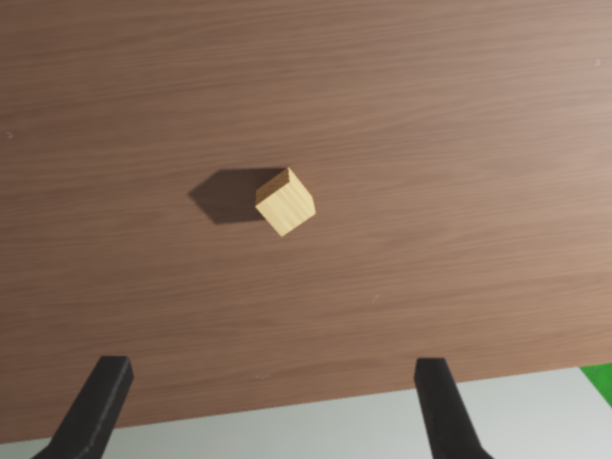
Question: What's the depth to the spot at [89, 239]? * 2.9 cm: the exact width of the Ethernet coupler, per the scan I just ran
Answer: approximately 32.2 cm

